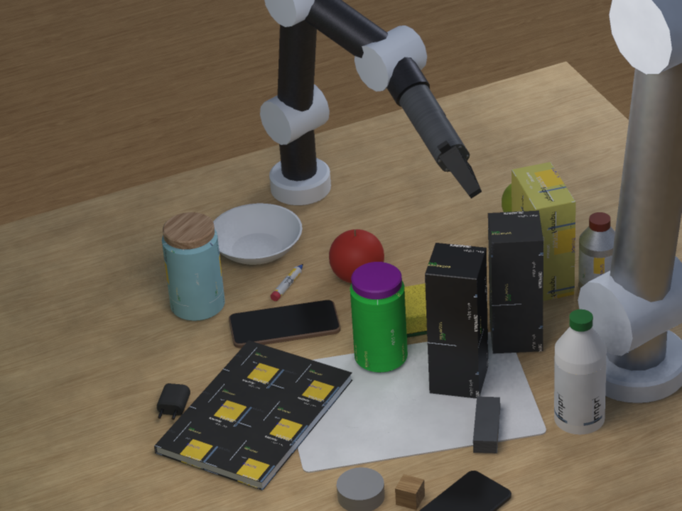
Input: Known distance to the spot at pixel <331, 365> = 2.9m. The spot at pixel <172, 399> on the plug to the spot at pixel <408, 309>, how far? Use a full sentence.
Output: The direct distance between the spot at pixel <172, 399> on the plug and the spot at pixel <408, 309> works out to 0.36m.
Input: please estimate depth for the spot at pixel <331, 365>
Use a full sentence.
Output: In camera coordinates, the spot at pixel <331, 365> has a depth of 2.9m.
